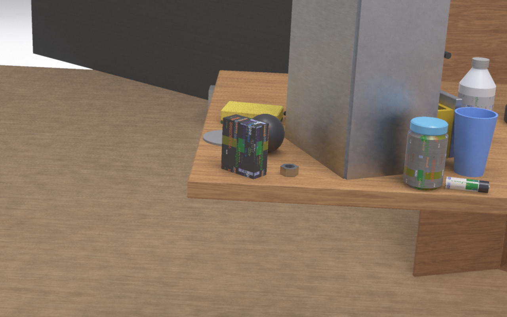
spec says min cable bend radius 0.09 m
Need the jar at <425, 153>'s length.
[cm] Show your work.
Depth ≈ 135.8 cm
Edge pixels: (421, 189), (430, 116)
Size in the image = √((430 - 421)² + (189 - 116)²) = 74 px
Focal length ≈ 890 px
Actual size = depth · size in the image / focal length = 135.8 · 74 / 890 = 11.3 cm
